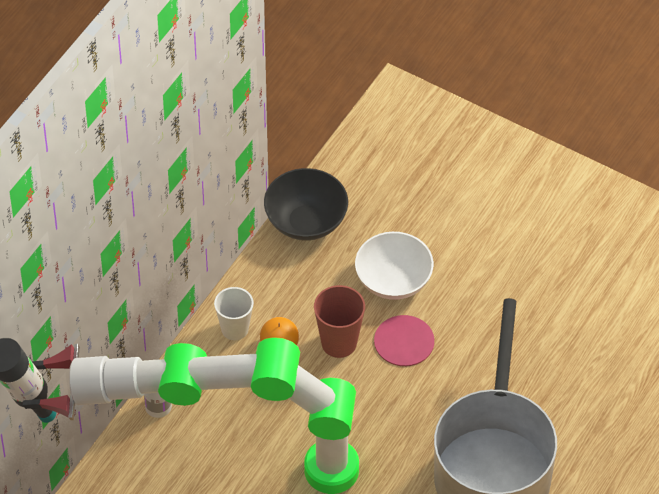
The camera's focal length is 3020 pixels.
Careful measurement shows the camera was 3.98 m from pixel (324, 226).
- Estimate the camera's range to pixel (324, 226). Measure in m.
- 3.98 m
